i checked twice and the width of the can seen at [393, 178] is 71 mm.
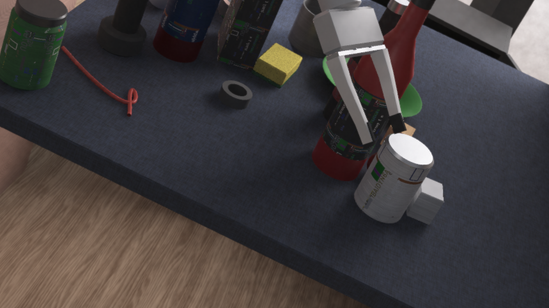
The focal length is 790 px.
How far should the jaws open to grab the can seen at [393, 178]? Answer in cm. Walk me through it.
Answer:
Actual size = 7.1 cm (given)
No estimate is needed, so the answer is 7.1 cm.
